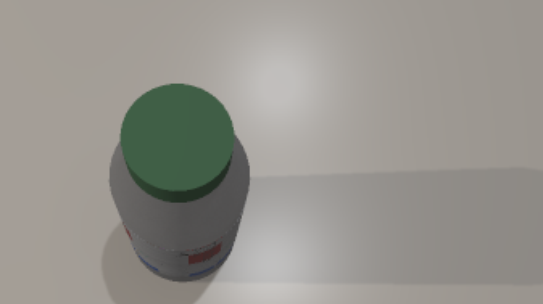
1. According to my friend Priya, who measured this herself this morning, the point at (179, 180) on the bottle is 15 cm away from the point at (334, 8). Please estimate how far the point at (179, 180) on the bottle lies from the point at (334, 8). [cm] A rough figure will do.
15 cm
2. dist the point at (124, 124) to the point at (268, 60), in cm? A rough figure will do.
13 cm
